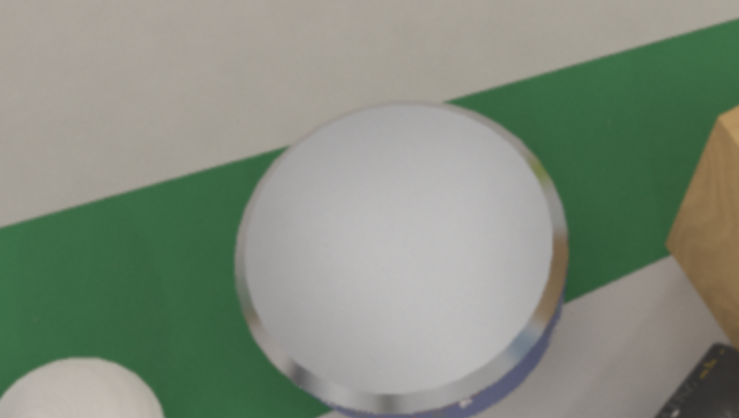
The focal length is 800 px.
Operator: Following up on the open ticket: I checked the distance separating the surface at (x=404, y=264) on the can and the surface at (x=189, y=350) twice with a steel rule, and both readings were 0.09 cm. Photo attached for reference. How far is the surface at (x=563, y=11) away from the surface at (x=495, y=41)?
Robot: 9.4 cm
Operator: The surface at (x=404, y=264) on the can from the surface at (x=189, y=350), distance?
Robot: It looks closer to 7.7 cm, so I'd double-check that 0.09 cm.
